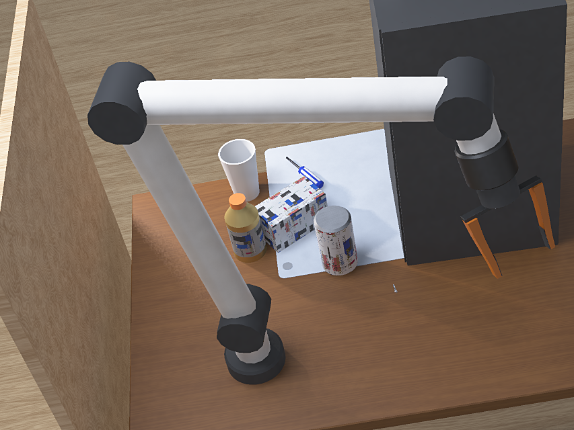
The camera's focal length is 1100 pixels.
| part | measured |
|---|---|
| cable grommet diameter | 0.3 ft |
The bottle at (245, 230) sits 6.5 ft from the camera.
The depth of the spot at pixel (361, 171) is 7.1 ft.
